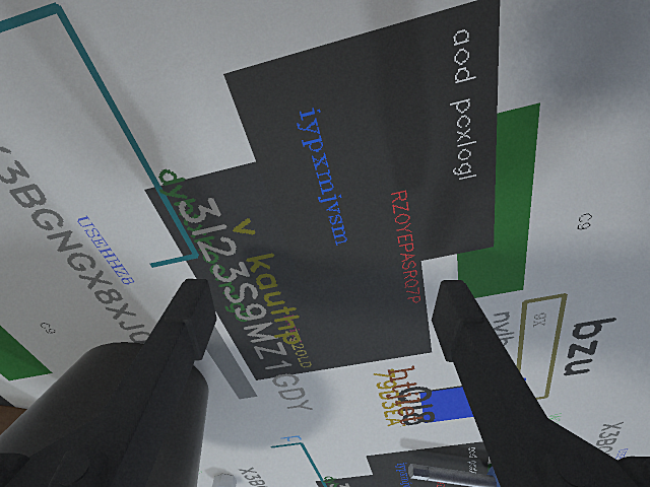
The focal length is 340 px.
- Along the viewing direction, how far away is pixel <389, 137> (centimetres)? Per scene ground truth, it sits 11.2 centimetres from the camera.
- 11.2 centimetres
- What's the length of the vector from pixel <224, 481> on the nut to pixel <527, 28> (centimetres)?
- 29.9 centimetres
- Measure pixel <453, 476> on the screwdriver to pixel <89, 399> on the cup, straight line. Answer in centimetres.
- 21.5 centimetres
